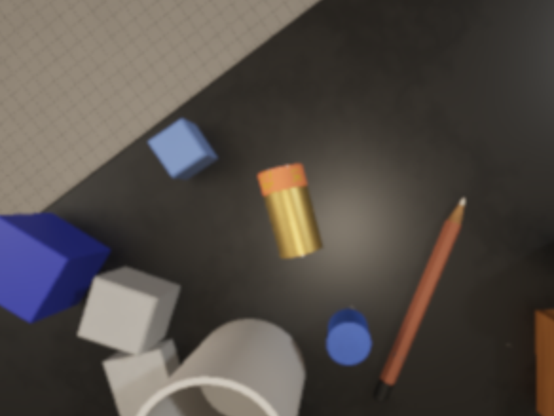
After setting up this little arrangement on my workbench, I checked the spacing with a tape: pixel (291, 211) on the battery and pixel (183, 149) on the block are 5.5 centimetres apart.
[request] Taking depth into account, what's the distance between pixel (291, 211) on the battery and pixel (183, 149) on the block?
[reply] 5.5 centimetres
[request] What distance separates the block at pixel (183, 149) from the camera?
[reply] roughly 19.7 centimetres
